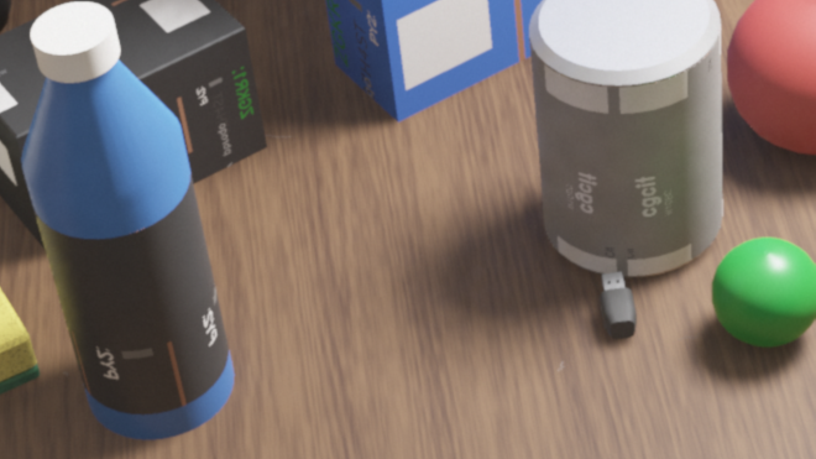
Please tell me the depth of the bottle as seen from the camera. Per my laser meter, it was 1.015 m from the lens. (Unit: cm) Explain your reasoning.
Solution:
Distance = 101.5 cm (from the question)
There's nothing to calculate: the depth is 101.5 cm.
